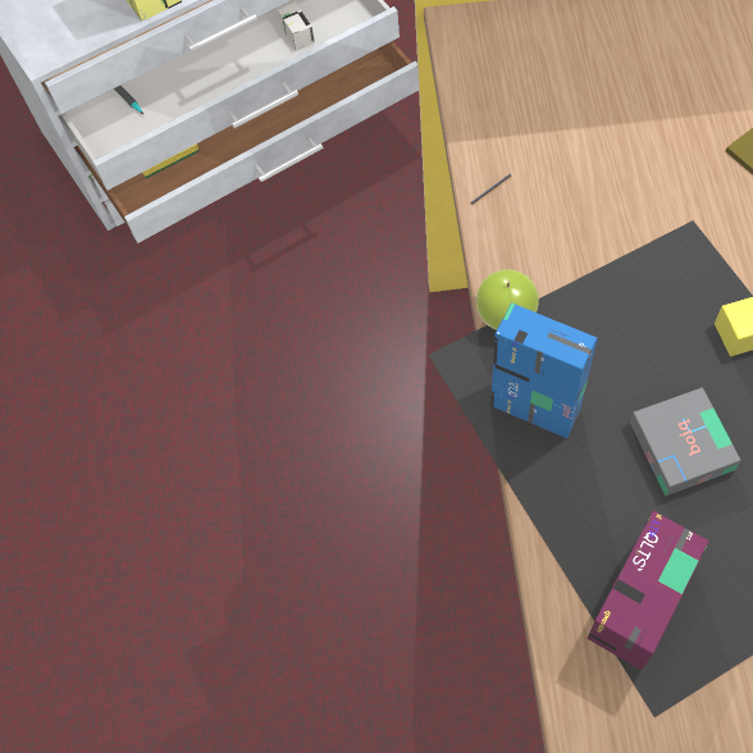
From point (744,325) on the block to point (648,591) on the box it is 327 mm.
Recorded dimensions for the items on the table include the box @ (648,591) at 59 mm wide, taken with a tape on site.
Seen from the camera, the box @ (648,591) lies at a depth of 1034 mm.
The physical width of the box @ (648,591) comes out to 59 mm.
